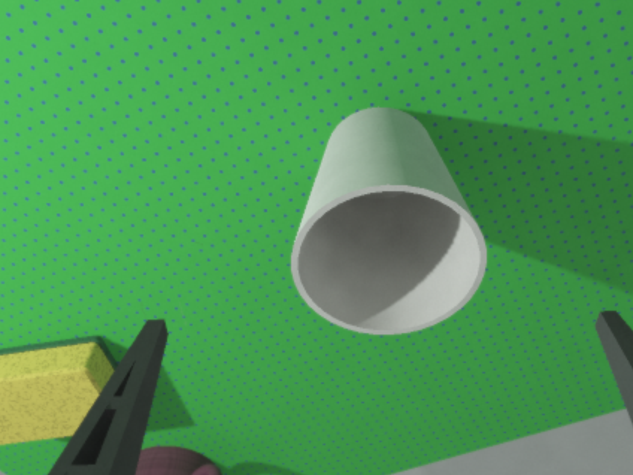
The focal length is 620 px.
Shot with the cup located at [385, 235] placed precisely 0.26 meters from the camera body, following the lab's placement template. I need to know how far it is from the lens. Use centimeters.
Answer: 26cm
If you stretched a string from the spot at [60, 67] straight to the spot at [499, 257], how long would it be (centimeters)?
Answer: ~21.1cm
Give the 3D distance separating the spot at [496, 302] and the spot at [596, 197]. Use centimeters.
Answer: ~7.5cm
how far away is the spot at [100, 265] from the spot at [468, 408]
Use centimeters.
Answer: ~22.3cm
